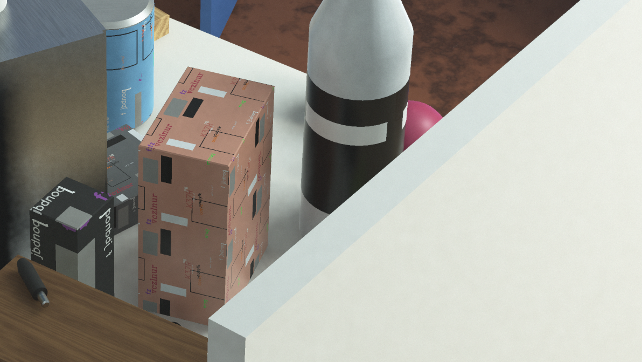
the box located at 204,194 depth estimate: 5.9ft
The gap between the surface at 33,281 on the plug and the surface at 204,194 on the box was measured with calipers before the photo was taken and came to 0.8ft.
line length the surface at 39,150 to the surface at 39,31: 0.3ft
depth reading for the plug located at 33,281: 5.2ft
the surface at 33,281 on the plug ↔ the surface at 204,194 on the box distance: 0.8ft
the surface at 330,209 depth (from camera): 6.3ft
